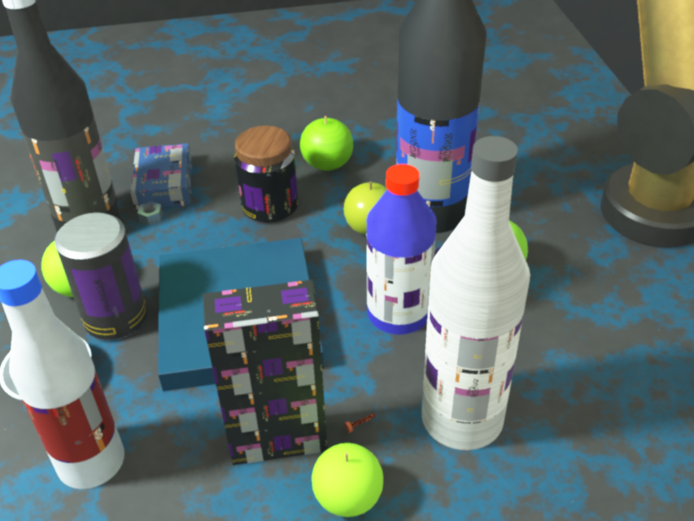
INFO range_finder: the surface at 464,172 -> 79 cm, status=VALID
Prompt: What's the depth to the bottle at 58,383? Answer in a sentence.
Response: In camera coordinates, the bottle at 58,383 has a depth of 54 cm.

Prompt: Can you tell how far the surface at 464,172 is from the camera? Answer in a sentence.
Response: The distance from the camera to the surface at 464,172 is 79 cm.

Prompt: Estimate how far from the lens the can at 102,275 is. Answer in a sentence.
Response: The scene depth at the can at 102,275 is 67.4 cm.

